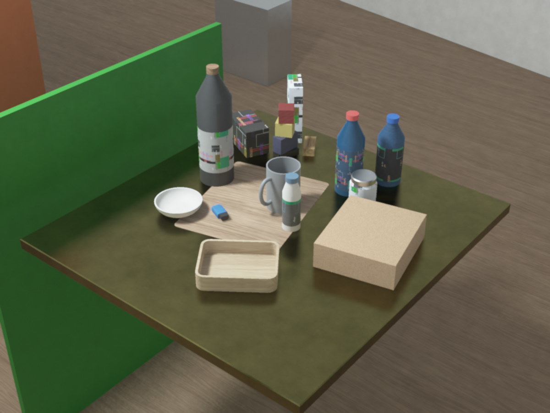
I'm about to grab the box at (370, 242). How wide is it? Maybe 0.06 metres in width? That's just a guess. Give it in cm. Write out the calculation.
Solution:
Distance ≈ 183.9 cm
Endpoints: (325, 227), (414, 253)
Apparent span = √((414 - 325)² + (253 - 227)²) = 93 px
Focal length ≈ 830 px
Actual span = distance · apparent span / focal length = 183.9 · 93 / 830 = 20.6 cm
